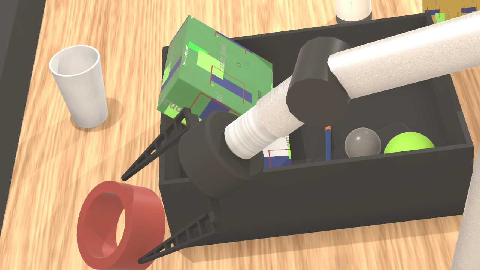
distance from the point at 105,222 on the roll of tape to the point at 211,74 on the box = 278 mm
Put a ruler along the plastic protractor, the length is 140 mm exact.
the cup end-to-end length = 128 mm
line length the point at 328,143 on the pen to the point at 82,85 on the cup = 379 mm
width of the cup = 67 mm
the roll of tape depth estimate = 1190 mm
